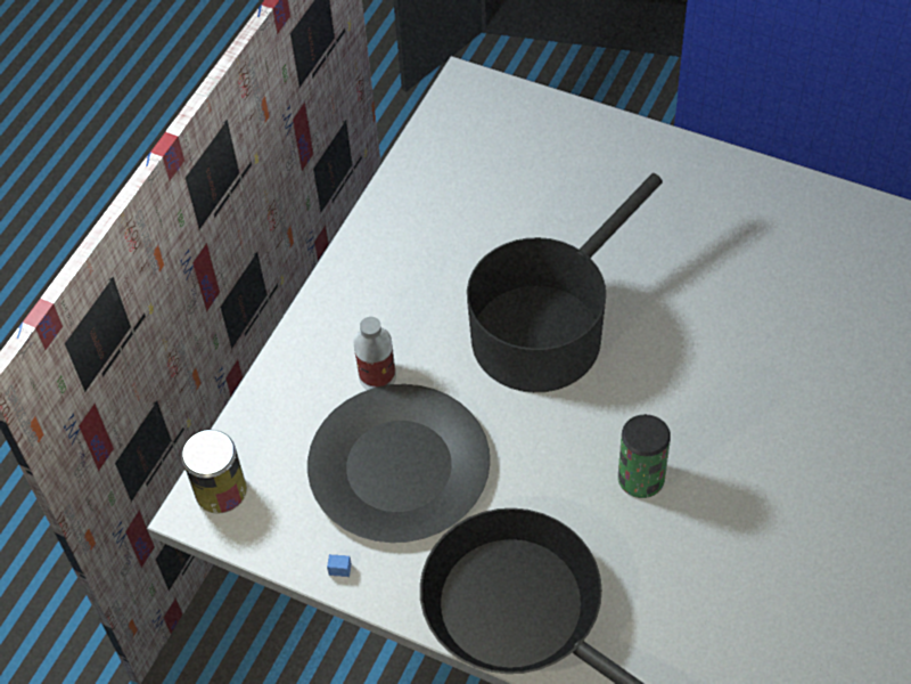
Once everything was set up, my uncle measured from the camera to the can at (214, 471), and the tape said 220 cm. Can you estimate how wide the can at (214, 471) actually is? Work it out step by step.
Depth = 220.0 cm, as given
Opposite edges: (189, 480), (239, 463)
Apparent size = sqrt((239 - 189)**2 + (480 - 463)**2) = 53 px
Focal length ~ 1600 px
Real size = depth * apparent size / focal length = 220.0 * 53 / 1600 = 7.3 cm
